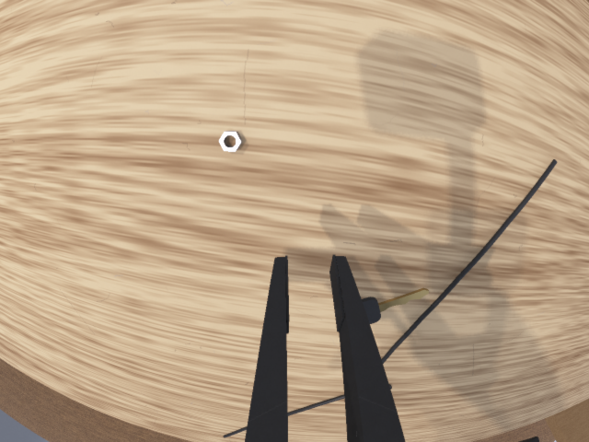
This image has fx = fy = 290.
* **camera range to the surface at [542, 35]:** 10.6cm.
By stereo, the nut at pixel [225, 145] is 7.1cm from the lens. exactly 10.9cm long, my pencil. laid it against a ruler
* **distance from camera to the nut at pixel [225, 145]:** 7.1cm.
